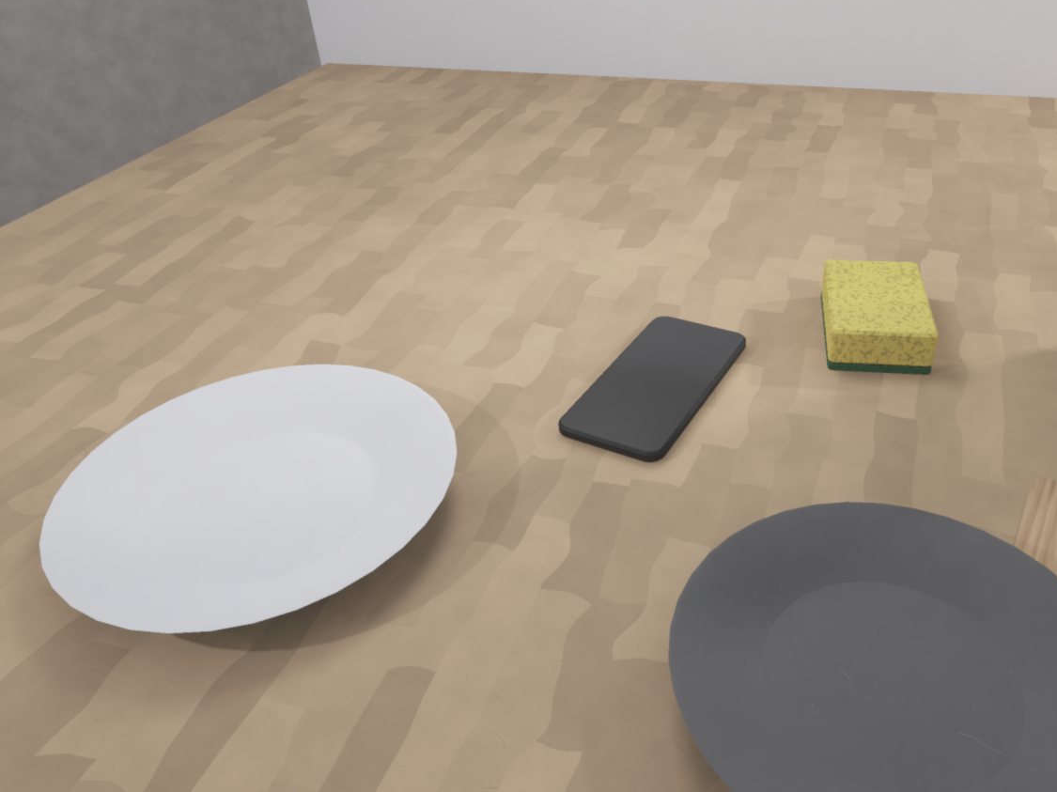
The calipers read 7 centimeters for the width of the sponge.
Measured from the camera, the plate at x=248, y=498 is 50 centimeters away.
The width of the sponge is 7 centimeters.
